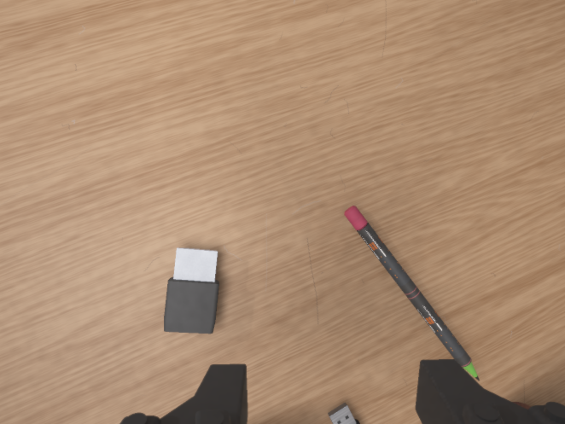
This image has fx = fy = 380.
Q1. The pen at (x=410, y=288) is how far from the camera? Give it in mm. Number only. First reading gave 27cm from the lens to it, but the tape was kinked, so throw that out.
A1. 219

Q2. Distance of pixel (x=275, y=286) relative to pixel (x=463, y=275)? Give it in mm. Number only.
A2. 119

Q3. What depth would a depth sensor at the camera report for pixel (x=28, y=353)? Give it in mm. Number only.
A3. 192

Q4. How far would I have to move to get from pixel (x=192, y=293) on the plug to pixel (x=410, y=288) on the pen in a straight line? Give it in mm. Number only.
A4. 123

